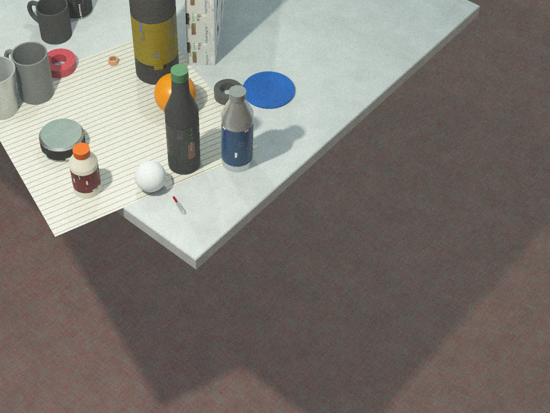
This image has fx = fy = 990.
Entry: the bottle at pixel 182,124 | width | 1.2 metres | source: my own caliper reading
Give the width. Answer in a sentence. Roughly 0.06 metres. The 1.2 metres figure must have the wrong number or unit.
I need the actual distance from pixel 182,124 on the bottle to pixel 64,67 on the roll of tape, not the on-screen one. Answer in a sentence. I'd say 0.39 metres.
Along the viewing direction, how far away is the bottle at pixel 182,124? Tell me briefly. About 1.72 metres.
